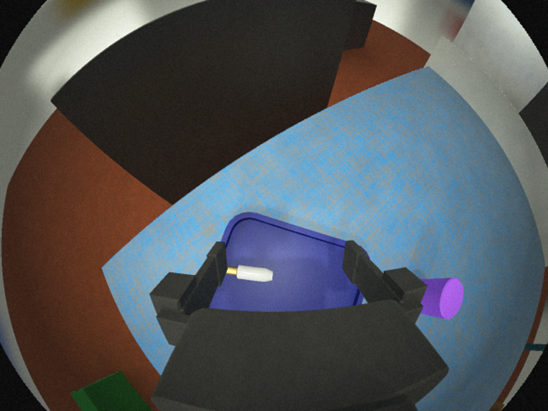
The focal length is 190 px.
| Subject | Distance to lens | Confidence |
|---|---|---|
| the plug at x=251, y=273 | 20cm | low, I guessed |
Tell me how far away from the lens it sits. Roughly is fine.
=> 17cm
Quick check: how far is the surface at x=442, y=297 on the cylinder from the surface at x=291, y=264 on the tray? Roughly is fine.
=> 15cm
